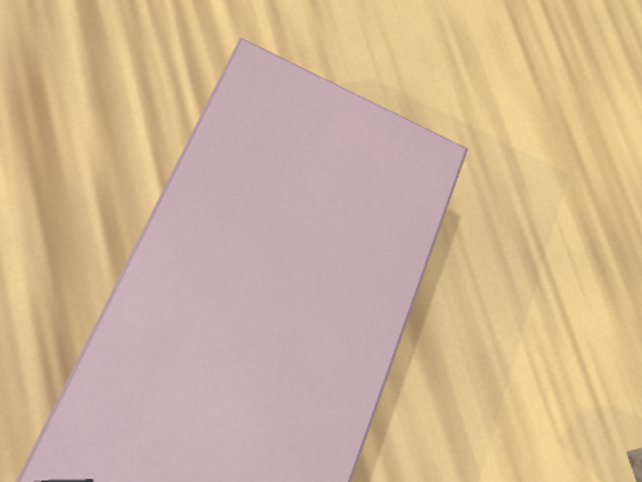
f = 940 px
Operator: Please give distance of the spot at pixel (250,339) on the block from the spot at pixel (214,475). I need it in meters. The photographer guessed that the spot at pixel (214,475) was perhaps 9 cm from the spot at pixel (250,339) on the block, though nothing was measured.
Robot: approx 0.024 m
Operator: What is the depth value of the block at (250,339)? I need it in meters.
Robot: Roughly 0.162 m.
